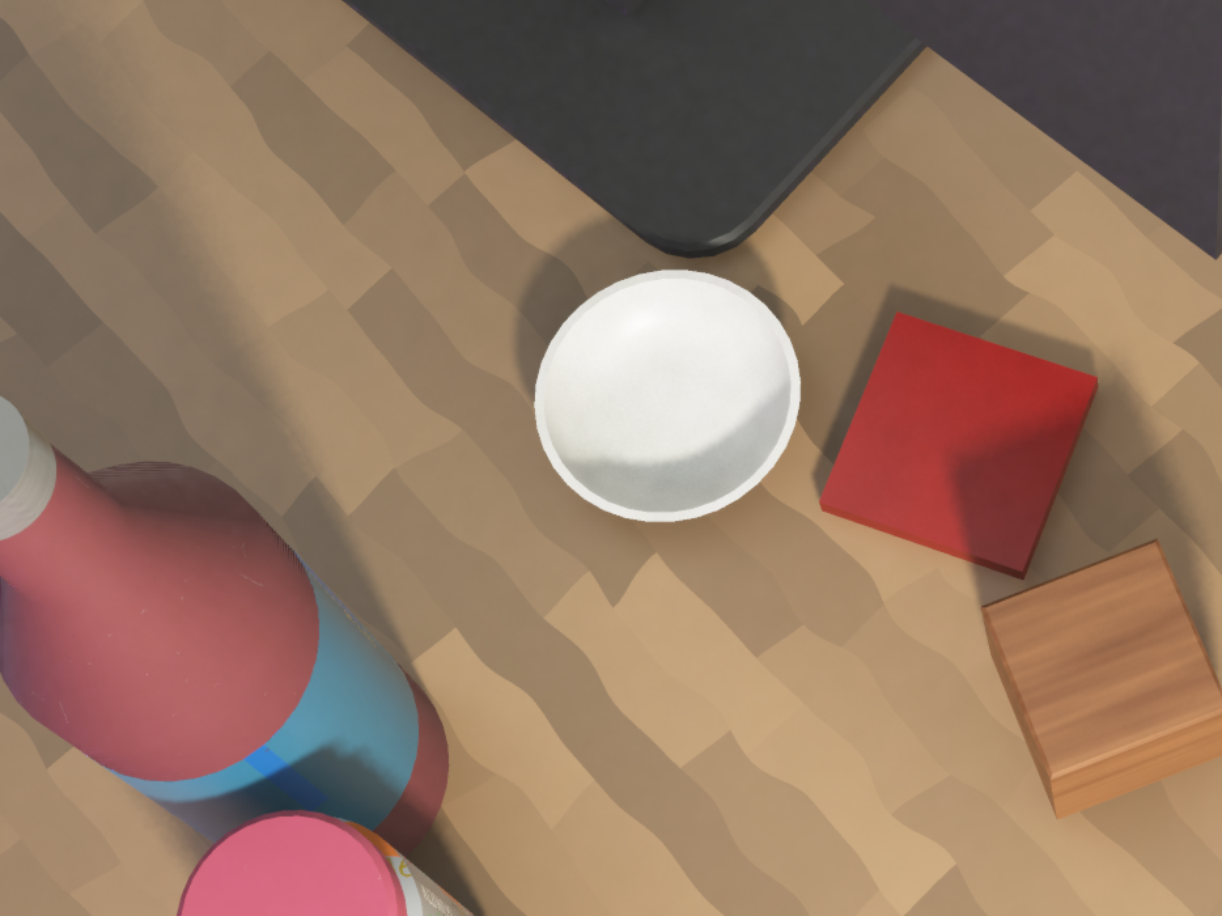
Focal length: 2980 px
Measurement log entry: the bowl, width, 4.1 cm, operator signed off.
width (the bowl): 4.1 cm
